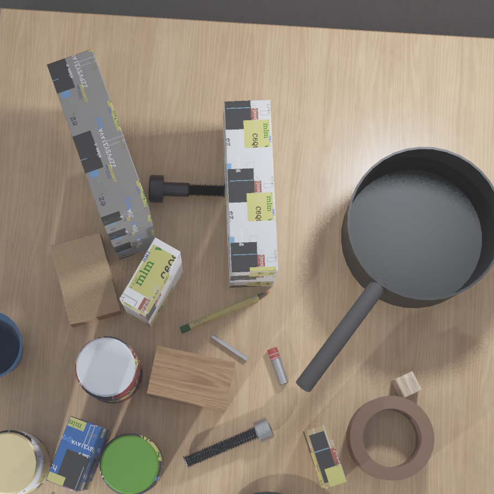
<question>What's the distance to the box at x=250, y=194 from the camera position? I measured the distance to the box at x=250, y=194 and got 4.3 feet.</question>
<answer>The distance between the lens and the box at x=250, y=194 is 4.3 feet.</answer>
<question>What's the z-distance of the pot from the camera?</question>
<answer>The pot has a depth from the camera of 4.6 feet.</answer>
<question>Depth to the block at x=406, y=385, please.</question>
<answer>The depth of the block at x=406, y=385 is 4.5 feet.</answer>
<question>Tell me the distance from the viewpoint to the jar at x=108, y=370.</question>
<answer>The jar at x=108, y=370 sits 4.2 feet from the camera.</answer>
